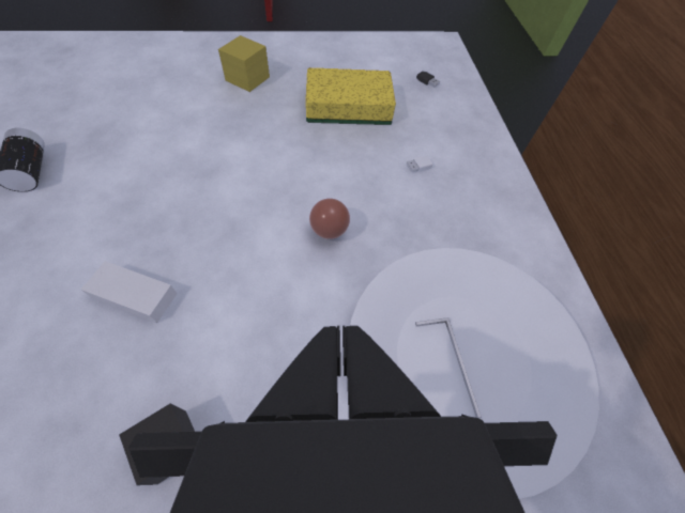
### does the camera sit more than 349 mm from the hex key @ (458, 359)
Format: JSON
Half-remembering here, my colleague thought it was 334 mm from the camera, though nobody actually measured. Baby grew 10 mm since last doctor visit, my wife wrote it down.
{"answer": false}

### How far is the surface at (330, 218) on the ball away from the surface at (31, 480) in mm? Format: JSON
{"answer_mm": 289}

